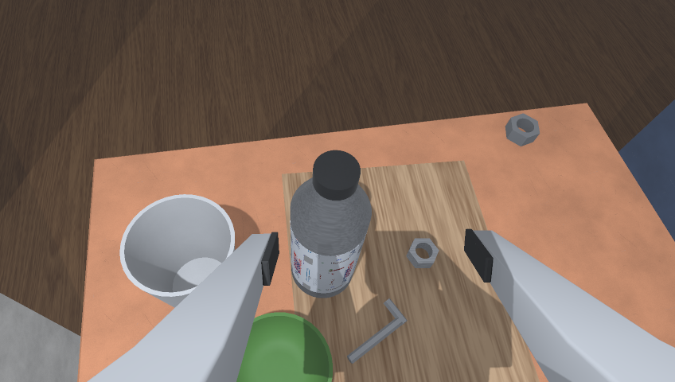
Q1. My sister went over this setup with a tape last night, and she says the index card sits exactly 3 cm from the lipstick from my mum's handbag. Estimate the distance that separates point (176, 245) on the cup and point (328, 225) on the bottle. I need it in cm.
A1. 16.2 centimeters

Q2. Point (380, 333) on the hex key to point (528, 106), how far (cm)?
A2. 144.5 centimeters

